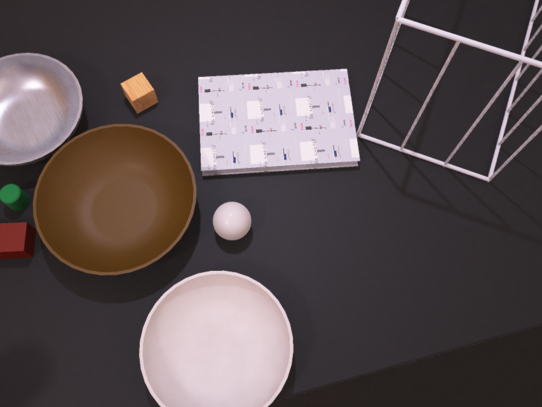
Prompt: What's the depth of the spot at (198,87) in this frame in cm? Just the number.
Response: 62.6

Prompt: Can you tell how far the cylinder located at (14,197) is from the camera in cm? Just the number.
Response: 56.5

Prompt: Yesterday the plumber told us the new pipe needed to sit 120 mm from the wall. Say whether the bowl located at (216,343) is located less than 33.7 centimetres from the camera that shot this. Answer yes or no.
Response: no

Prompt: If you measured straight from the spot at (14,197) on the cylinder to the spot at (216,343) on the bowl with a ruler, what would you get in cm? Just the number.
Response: 25.7

